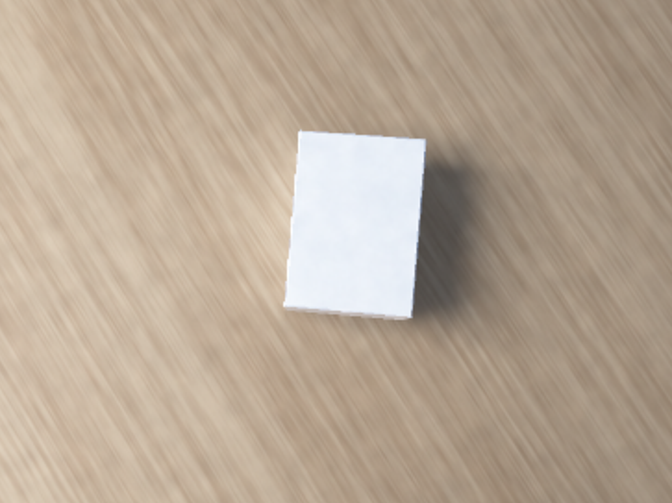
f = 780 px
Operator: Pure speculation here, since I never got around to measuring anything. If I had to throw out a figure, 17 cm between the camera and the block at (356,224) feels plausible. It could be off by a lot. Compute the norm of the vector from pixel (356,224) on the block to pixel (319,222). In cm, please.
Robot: 0.9
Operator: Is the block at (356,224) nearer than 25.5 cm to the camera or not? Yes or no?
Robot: yes
